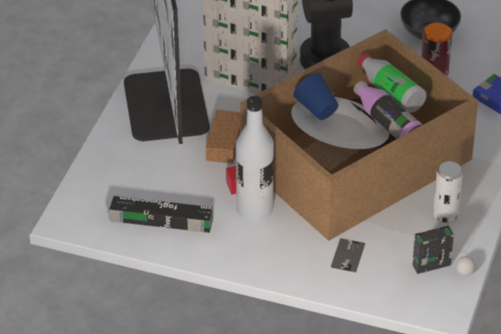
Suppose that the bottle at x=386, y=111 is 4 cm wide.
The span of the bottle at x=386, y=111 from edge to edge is 4 cm.
